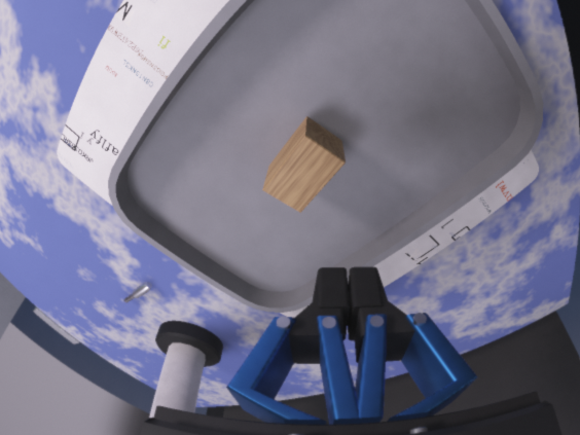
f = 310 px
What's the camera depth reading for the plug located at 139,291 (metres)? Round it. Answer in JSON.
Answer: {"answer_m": 0.31}
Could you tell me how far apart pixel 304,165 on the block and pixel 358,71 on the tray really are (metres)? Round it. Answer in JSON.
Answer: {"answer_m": 0.07}
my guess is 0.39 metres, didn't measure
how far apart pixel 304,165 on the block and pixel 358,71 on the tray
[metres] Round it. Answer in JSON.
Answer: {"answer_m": 0.07}
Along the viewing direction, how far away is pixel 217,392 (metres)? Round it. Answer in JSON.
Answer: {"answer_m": 0.51}
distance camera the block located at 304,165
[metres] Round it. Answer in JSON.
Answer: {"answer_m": 0.18}
